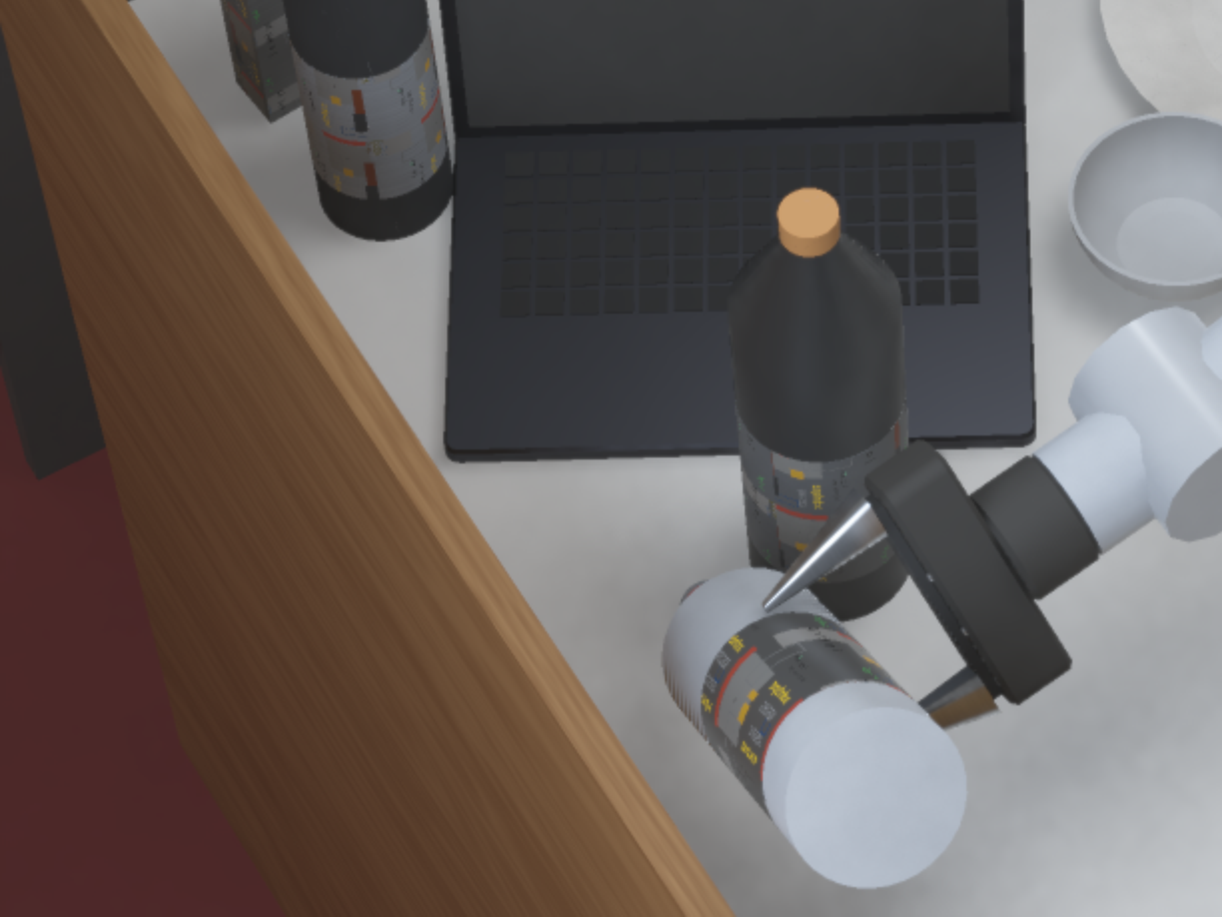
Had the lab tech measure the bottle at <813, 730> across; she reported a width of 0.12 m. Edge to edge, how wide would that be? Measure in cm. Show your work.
True size ≈ 12.0 cm (from the question)
Answer: 12.0 cm
